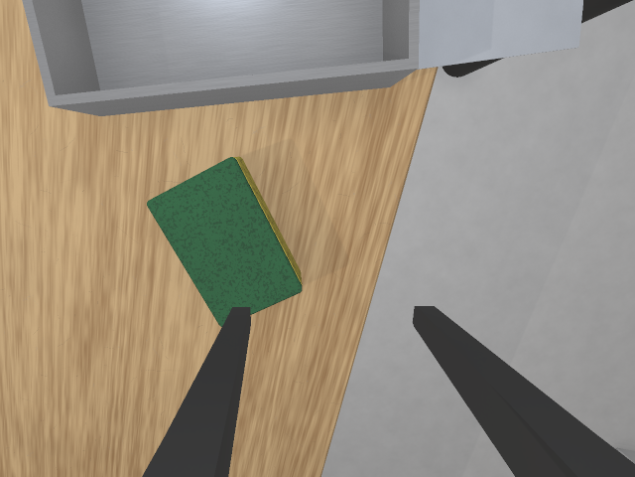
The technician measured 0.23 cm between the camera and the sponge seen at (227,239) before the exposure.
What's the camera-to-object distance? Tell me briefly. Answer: 0.23 cm can't be right. It looks like about 0.226 m.
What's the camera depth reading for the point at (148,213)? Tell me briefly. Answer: It's roughly 0.252 m from the lens.
